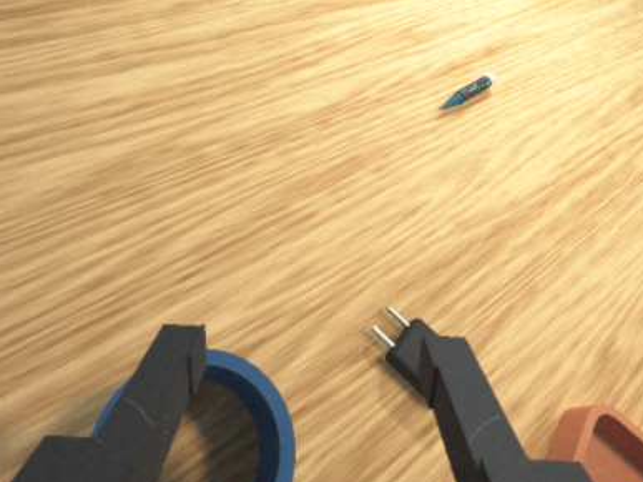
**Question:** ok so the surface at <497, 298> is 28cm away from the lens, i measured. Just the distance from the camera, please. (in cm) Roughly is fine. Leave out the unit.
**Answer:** 28

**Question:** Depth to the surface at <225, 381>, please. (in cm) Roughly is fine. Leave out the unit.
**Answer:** 20

